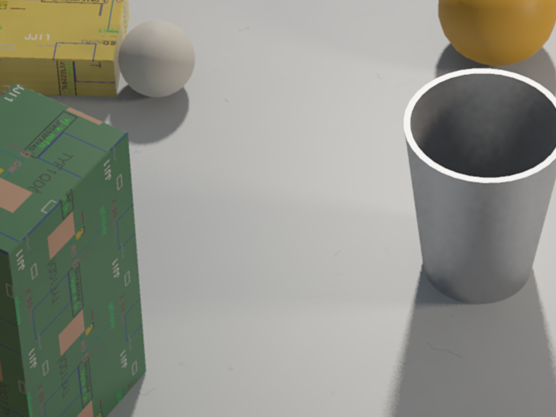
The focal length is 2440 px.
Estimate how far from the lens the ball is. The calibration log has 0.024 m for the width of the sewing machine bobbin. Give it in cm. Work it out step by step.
Actual size ≈ 4.4 cm
Endpoints: (118, 58), (195, 58)
Size in the image = 195 - 118 = 77 px
Depth = focal length × actual size / size in the image = 2440 × 4.4 / 77 = 139.4 cm
